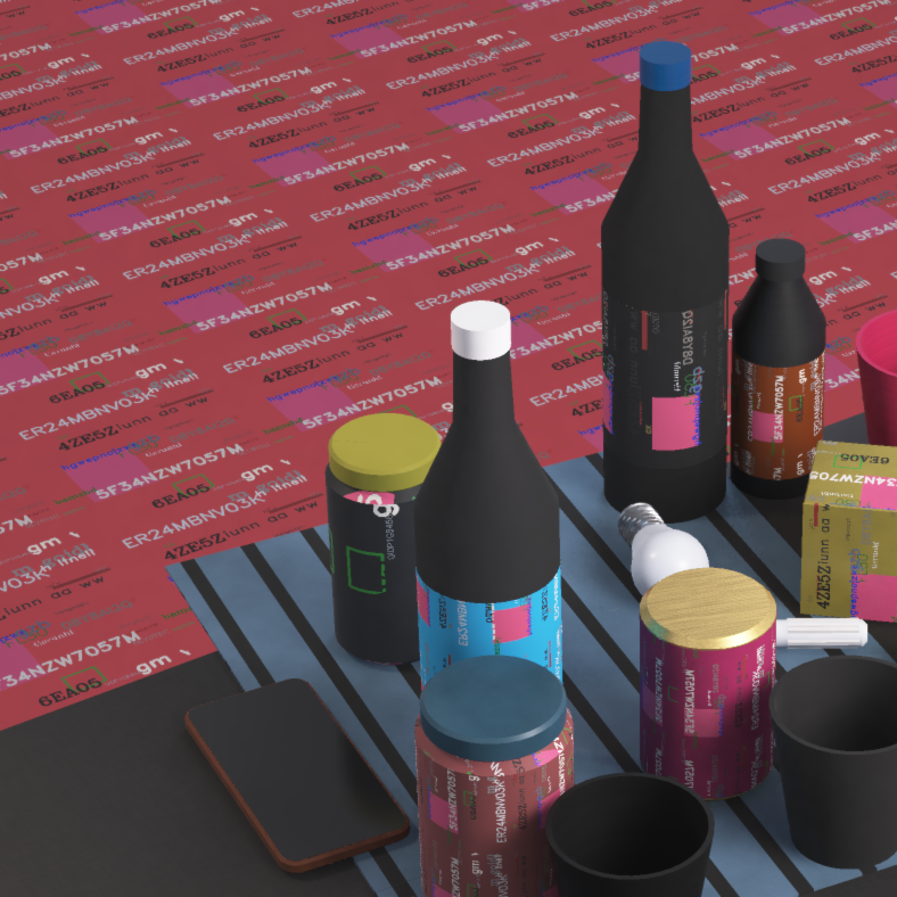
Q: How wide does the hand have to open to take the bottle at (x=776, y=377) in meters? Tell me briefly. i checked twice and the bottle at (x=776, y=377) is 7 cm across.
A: 0.07 m wide.
